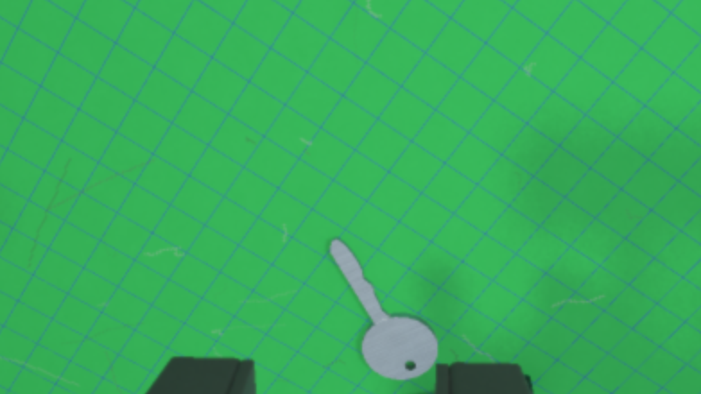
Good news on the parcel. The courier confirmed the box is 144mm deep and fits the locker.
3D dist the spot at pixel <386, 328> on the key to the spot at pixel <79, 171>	106mm.
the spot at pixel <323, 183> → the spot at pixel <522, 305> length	76mm.
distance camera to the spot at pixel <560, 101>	249mm.
